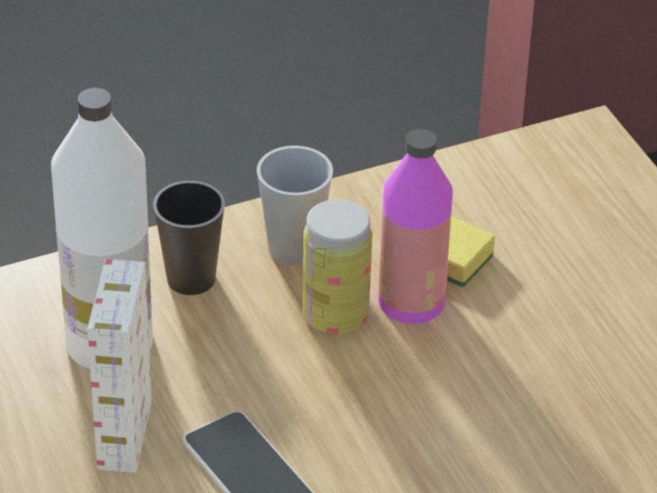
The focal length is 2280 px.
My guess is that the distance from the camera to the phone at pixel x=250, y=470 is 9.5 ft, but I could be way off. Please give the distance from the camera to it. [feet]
7.1 ft.
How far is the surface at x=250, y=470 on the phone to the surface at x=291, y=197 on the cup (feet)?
1 ft.
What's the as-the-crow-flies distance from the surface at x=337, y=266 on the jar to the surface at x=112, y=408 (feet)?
0.9 ft.
